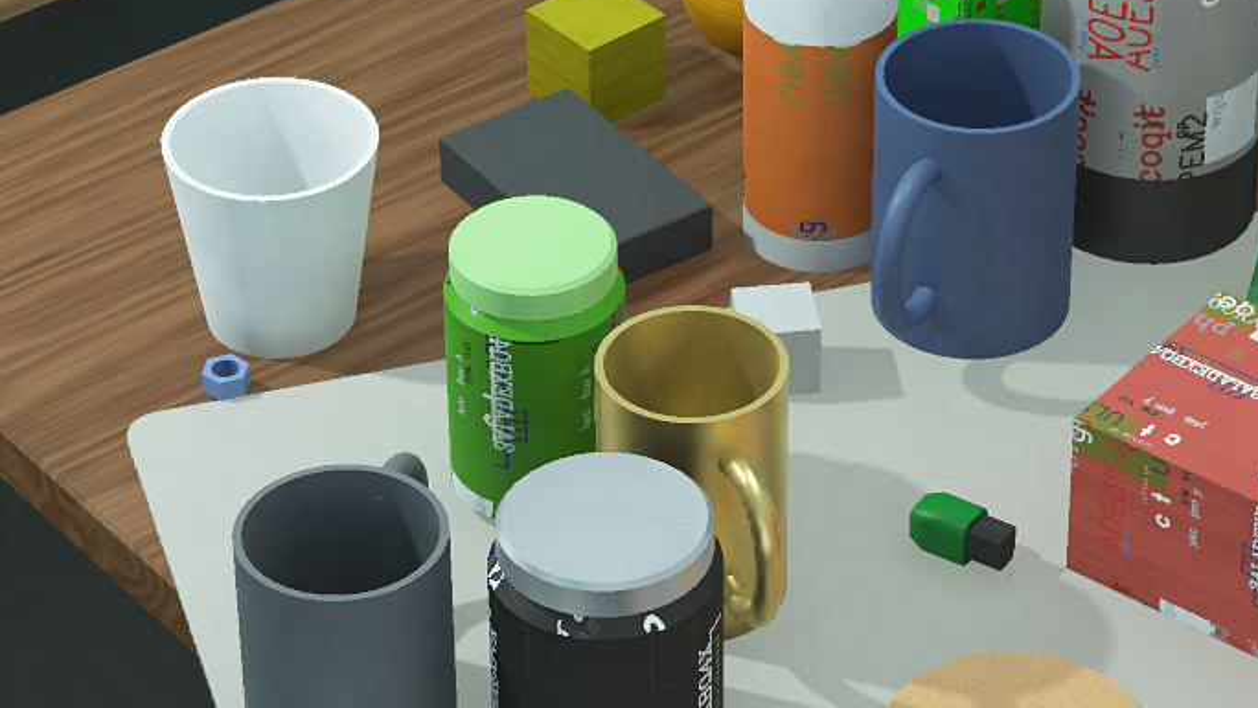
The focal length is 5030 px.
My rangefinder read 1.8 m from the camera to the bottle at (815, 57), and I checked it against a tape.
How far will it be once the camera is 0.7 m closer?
Going by the figure you gave, it's 1.1 m.
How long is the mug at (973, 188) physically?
It's 0.12 m long.
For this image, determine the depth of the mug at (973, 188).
It's 1.76 m away.
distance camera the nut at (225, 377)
1.78 m from the camera.
